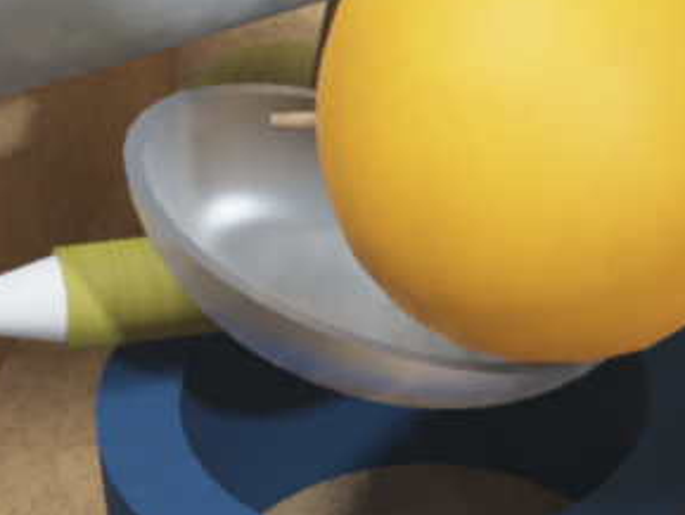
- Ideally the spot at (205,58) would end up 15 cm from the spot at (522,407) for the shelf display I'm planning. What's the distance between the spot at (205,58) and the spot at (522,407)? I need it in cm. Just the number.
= 15.1
